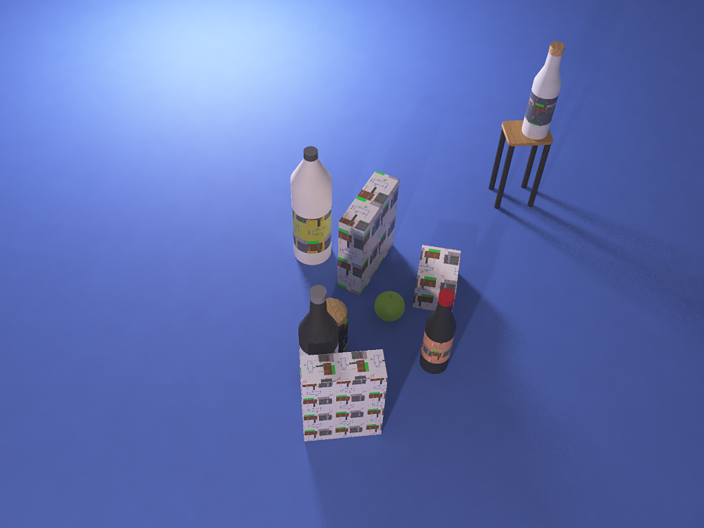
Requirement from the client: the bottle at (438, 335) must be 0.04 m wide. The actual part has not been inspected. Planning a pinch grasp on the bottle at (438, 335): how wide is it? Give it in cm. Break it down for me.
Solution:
Depth ≈ 150.3 cm
Opposite edges: (424, 328), (453, 334)
Size in the image = √((453 − 424)² + (334 − 328)²) = 30 px
Focal length ≈ 770 px
Real size = depth × size in the image / focal length = 150.3 × 30 / 770 = 5.9 cm
